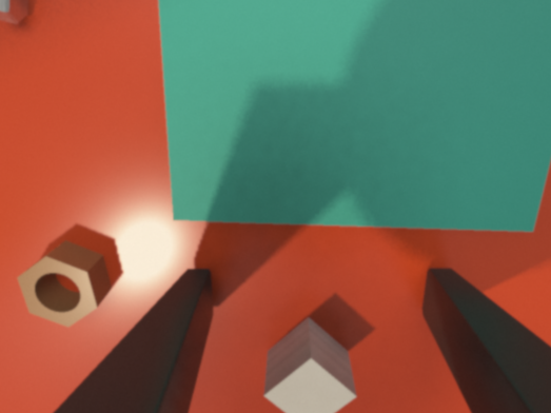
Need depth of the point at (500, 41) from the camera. around 3.7 in
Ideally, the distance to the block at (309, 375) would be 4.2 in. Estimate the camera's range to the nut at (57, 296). around 4.7 in
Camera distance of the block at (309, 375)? around 4.3 in
